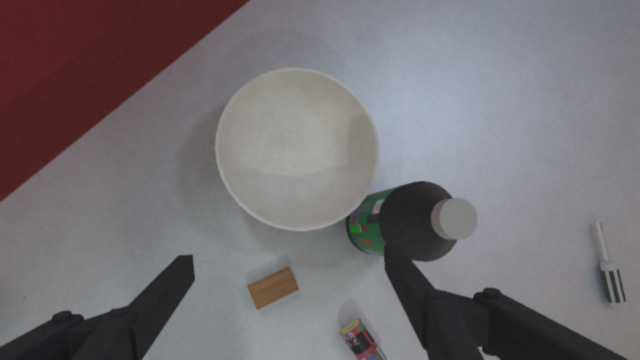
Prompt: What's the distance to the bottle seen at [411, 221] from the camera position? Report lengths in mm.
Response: 326 mm.

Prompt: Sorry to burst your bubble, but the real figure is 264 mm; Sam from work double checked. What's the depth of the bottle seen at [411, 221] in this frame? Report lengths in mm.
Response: 264 mm.

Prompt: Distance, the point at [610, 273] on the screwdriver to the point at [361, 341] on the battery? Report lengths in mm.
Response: 266 mm.

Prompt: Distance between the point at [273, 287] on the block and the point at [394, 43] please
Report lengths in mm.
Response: 259 mm.

